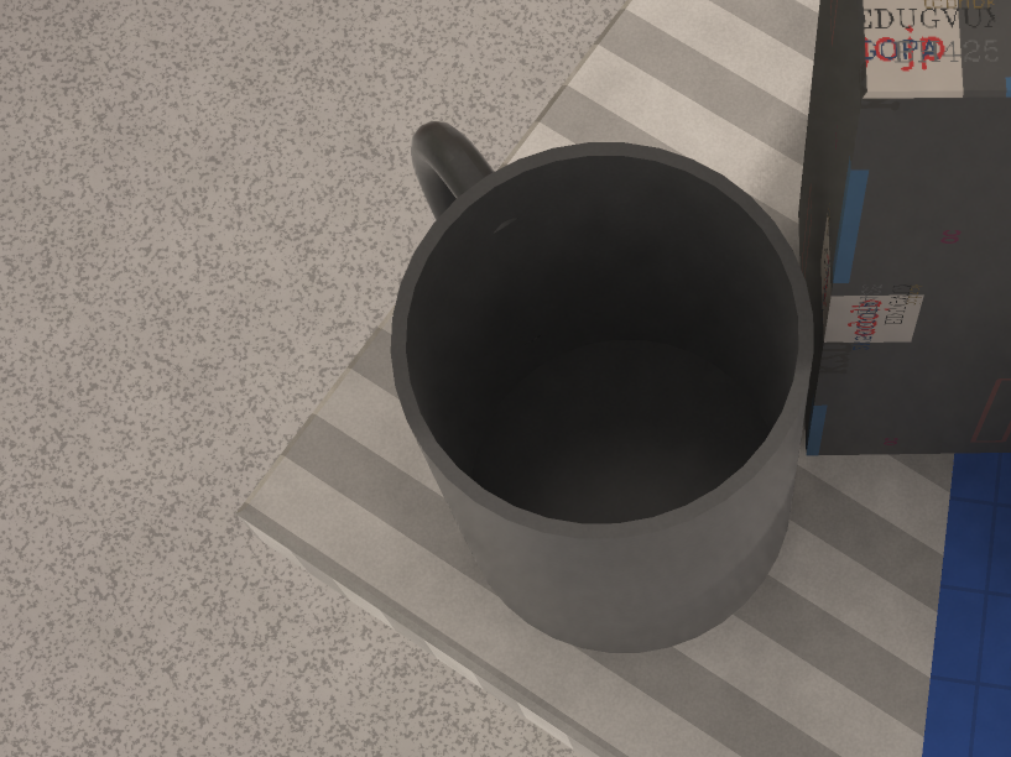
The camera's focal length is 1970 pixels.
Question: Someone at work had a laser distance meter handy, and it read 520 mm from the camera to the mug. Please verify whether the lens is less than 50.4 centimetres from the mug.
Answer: no

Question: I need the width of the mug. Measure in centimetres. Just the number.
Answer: 8.4

